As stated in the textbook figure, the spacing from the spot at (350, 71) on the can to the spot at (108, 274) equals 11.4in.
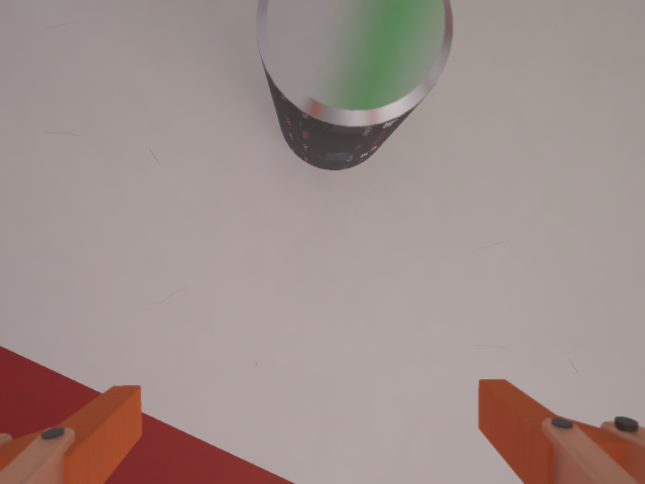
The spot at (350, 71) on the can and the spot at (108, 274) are 11.4in apart.
